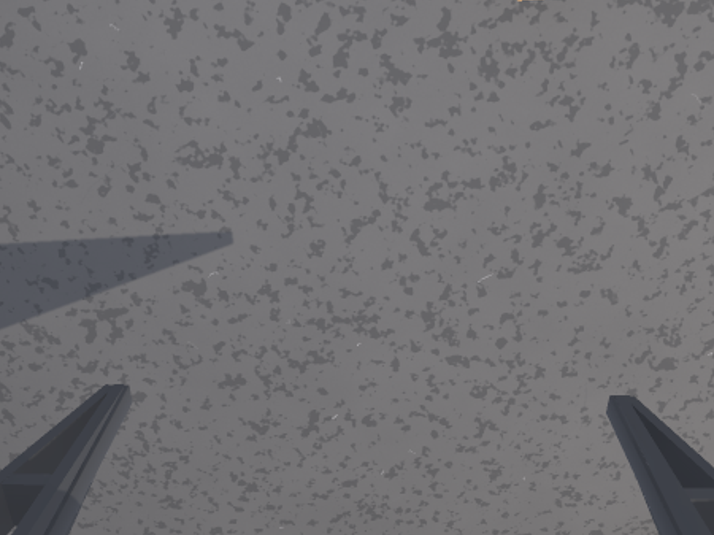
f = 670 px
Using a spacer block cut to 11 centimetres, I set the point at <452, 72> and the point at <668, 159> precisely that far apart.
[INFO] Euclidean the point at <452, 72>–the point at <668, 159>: 11 centimetres
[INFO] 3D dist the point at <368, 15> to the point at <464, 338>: 17 centimetres
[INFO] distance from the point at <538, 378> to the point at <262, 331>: 15 centimetres
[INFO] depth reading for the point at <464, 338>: 36 centimetres
